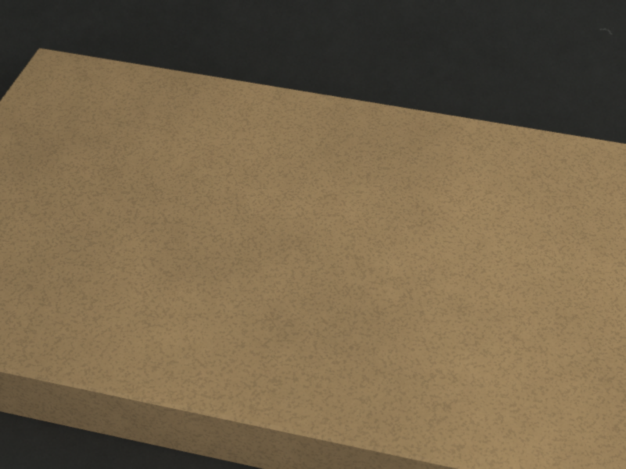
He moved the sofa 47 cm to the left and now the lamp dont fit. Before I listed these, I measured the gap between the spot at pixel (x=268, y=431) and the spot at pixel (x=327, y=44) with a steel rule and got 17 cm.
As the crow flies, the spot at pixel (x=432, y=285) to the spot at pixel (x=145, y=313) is 7 cm.
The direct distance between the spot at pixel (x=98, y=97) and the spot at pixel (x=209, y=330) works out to 10 cm.
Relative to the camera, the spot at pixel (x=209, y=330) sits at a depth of 25 cm.
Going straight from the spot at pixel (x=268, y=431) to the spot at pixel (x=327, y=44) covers 17 cm.
